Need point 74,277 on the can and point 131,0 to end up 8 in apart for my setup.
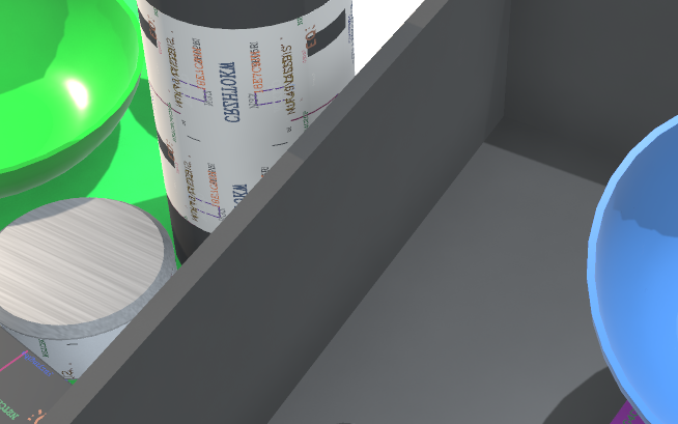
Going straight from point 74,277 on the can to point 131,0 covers 10 in.
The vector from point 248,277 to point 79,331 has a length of 4 in.
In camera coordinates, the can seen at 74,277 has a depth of 25 in.
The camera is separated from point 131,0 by 33 in.
